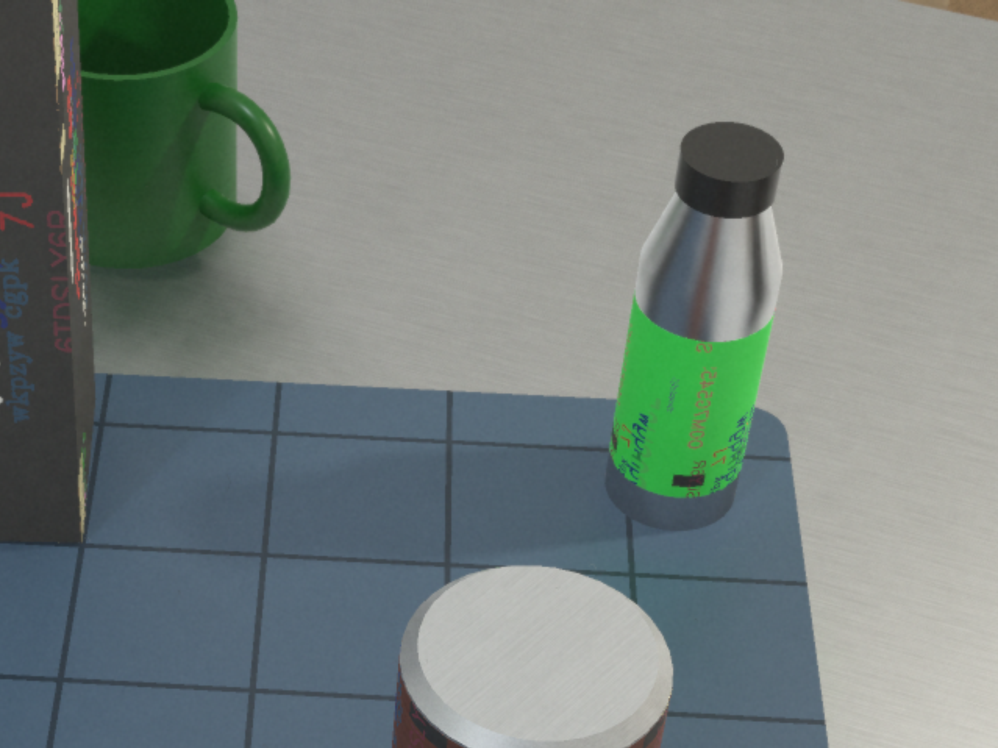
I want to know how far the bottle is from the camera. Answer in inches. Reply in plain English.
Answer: It's about 28.7 inches away.
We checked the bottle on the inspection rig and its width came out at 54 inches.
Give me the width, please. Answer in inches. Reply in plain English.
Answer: I think there's been a mix-up: it looks like 1.6 inches, not 54 inches.
